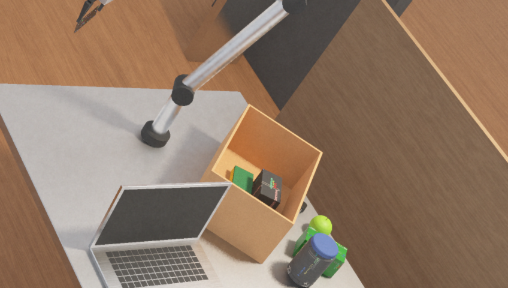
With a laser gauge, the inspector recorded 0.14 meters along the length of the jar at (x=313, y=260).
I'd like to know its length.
0.14 meters
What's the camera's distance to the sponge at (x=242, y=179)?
2.71 meters
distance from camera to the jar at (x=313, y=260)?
2.51 meters
